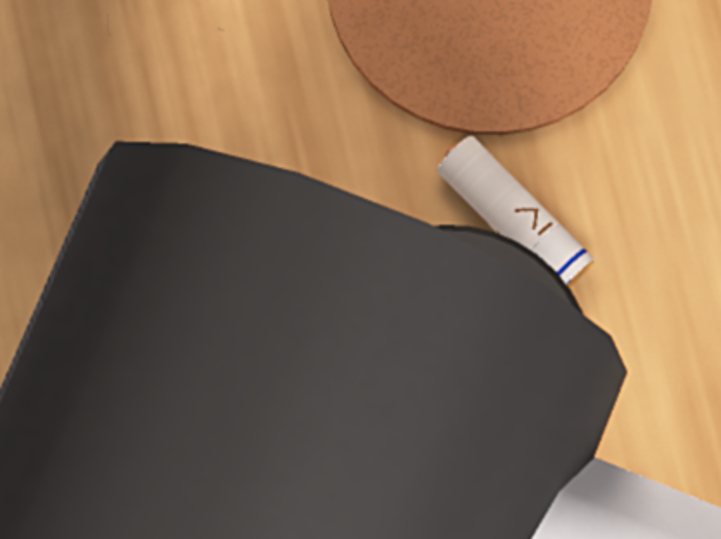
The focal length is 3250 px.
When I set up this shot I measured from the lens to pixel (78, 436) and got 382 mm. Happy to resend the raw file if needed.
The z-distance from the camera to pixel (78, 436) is 382 mm.
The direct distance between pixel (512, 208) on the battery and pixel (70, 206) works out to 126 mm.
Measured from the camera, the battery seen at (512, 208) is 912 mm away.
